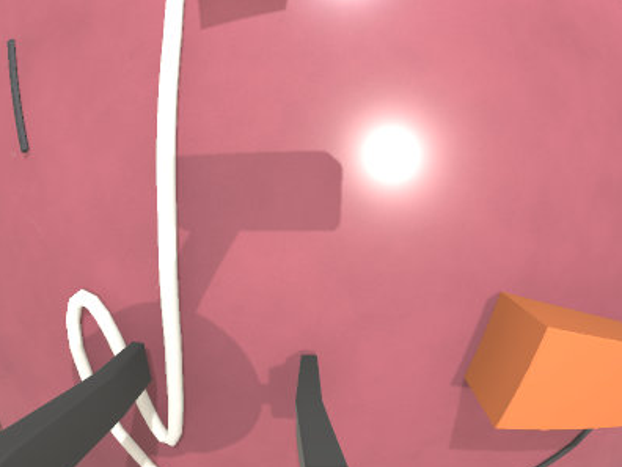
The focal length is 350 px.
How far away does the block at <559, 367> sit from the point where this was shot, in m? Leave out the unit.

0.084

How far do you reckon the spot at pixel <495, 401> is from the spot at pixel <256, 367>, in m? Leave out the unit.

0.089

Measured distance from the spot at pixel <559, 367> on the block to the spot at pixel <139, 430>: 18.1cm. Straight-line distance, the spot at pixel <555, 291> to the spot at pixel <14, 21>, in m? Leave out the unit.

0.281

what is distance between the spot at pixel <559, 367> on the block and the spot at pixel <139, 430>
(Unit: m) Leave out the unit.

0.181

